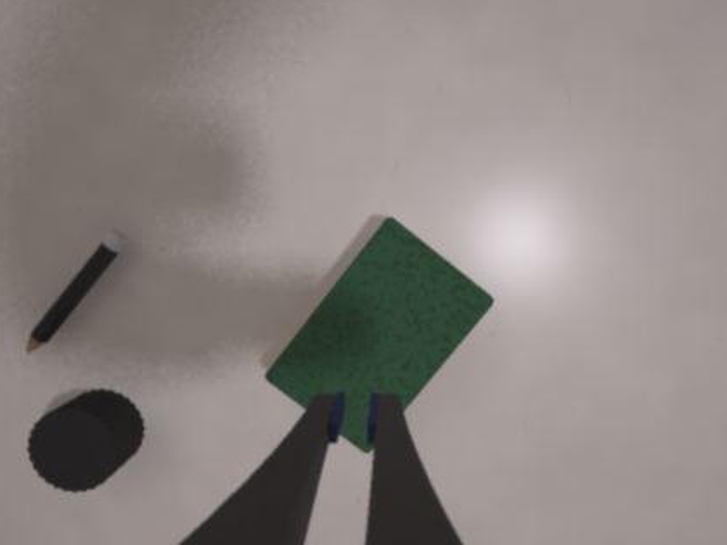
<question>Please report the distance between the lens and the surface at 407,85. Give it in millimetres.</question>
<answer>276 mm</answer>
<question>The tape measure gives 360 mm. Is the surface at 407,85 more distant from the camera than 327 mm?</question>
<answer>yes</answer>
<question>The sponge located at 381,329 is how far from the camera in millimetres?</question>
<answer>340 mm</answer>
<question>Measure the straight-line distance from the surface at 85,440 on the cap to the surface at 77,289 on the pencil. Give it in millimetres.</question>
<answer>104 mm</answer>
